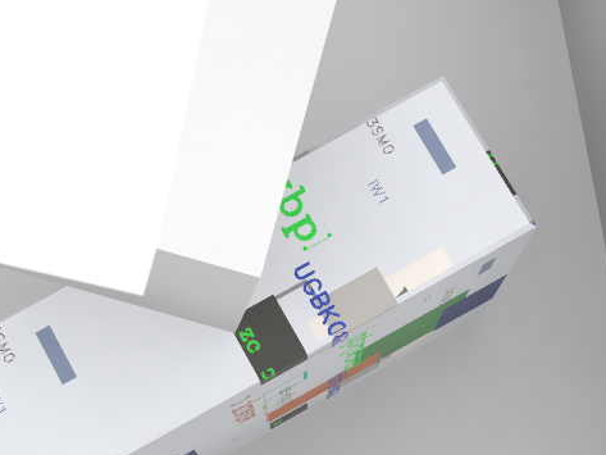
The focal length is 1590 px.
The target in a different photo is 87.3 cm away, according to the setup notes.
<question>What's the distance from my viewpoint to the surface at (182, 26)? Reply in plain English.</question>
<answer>The z-distance from the camera to the surface at (182, 26) is 19.3 cm.</answer>
